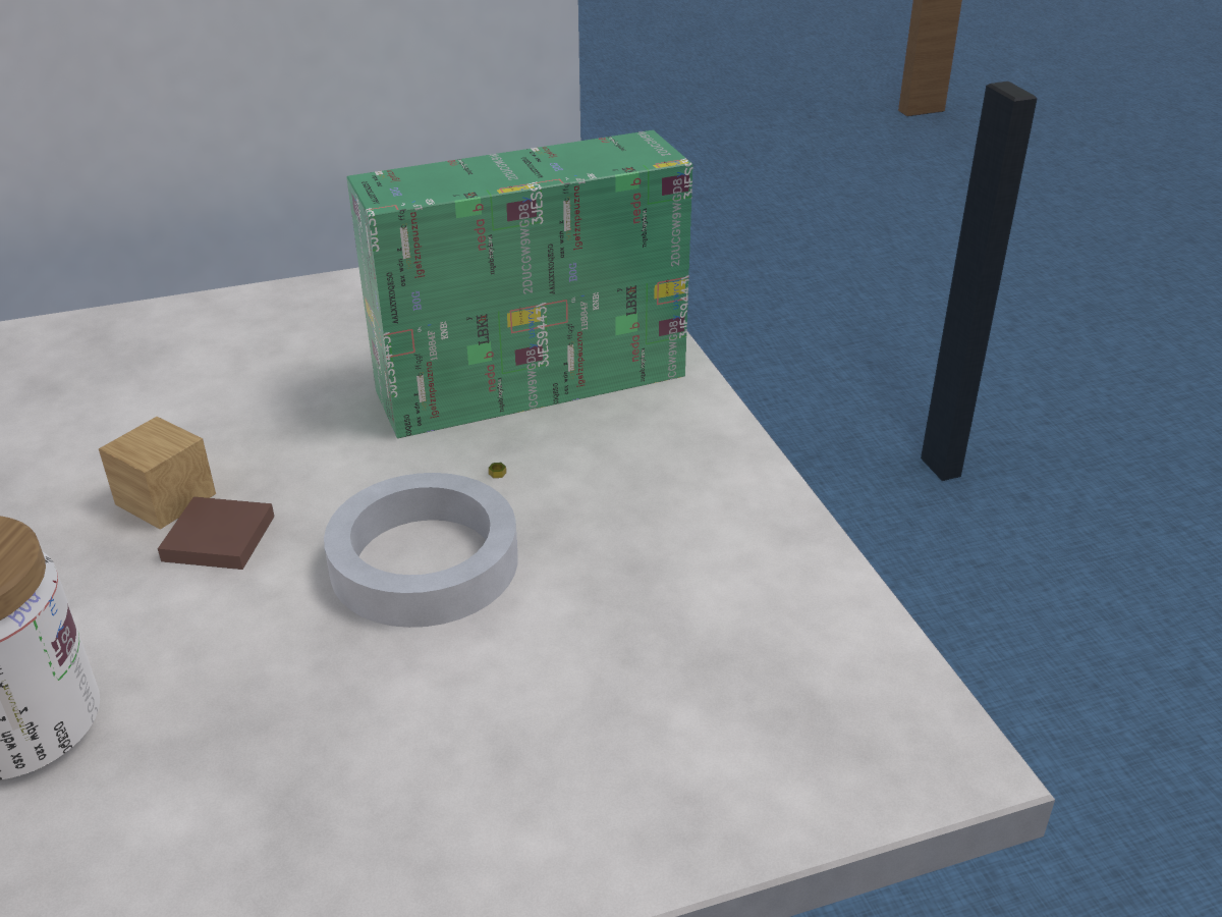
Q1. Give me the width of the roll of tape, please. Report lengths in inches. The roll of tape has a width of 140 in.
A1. Roughly 4 in. The 140 in figure must have the wrong number or unit.

